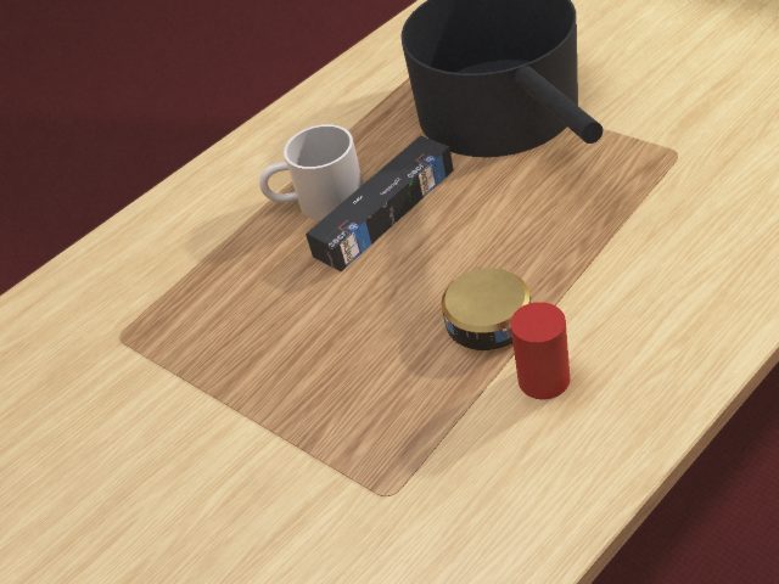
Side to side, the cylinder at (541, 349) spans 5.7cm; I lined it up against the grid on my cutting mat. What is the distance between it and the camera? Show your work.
Actual size = 5.7 cm (as stated)
Edges: (515, 352), (567, 348)
Size in the image = √((567 - 515)² + (352 - 348)²) = 52 px
Focal length ≈ 1030 px
Depth = focal length × actual size / size in the image = 1030 × 5.7 / 52 = 112.9 cm
